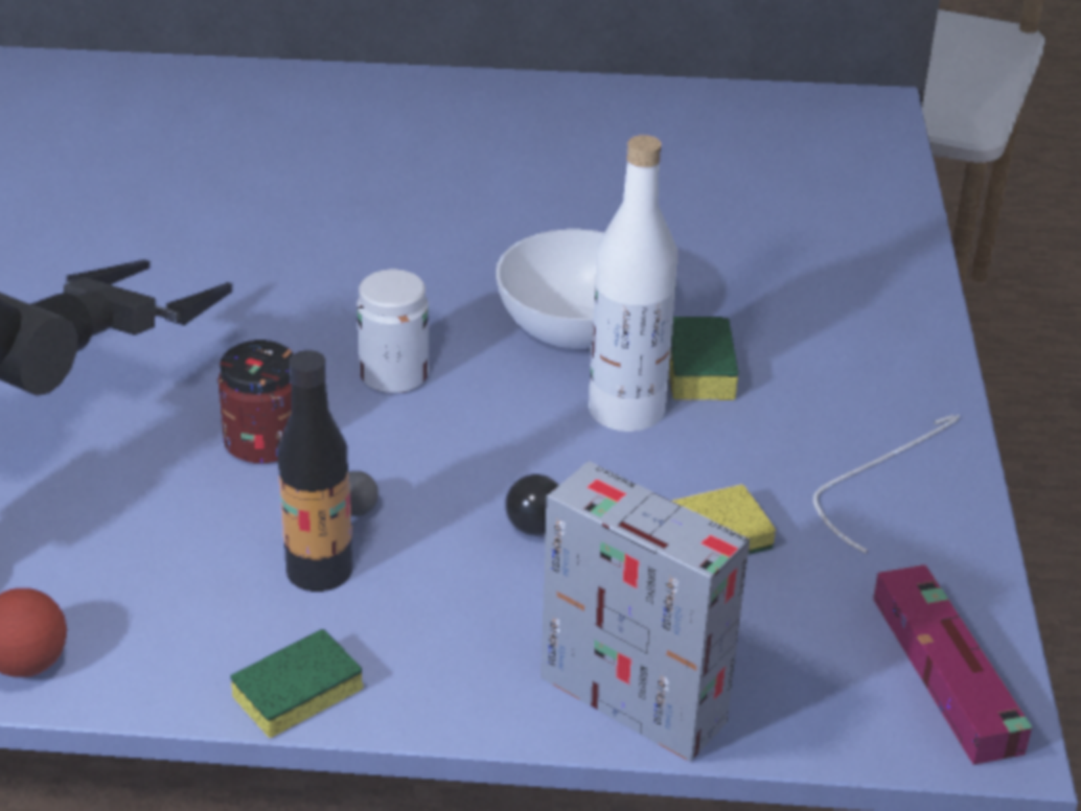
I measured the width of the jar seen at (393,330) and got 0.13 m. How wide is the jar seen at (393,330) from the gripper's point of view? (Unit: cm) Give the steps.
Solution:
True size = 13.0 cm (your figure)
There's nothing to calculate: the width is 13.0 cm.
